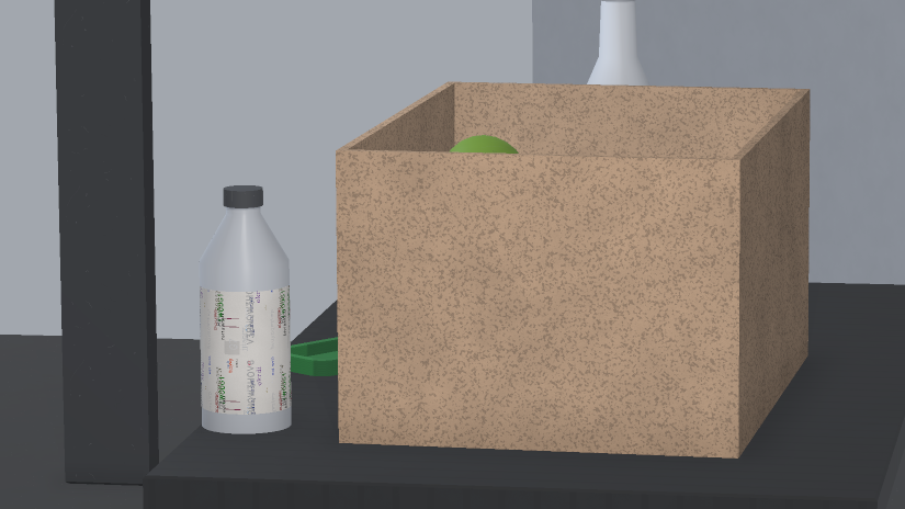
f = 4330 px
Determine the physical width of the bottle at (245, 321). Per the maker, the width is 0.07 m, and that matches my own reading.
0.07 m
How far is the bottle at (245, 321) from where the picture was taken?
roughly 3.4 m
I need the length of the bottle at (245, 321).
roughly 0.2 m
